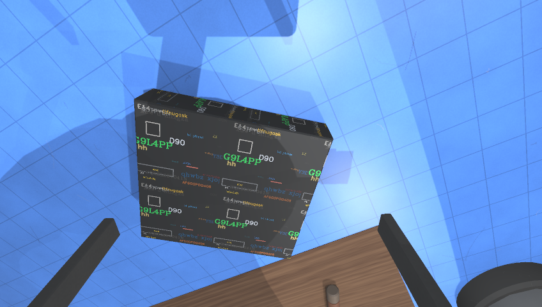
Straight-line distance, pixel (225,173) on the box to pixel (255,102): 48 mm.
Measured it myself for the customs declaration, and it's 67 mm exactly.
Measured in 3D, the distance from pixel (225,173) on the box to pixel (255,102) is 67 mm.
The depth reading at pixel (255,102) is 217 mm.
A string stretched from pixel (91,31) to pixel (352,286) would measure 398 mm.
